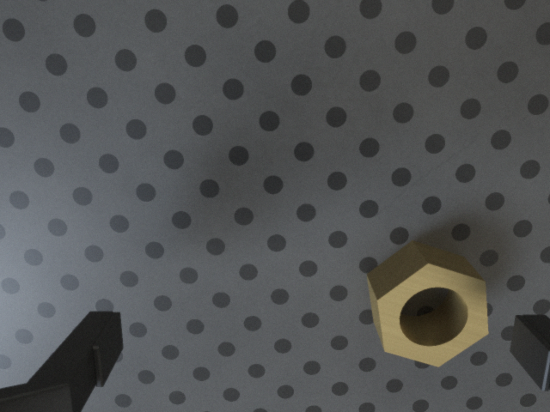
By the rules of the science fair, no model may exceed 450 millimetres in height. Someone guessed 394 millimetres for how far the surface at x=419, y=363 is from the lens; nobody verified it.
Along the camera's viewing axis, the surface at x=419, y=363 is 142 millimetres out.
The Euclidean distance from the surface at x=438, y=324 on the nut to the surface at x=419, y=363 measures 18 millimetres.
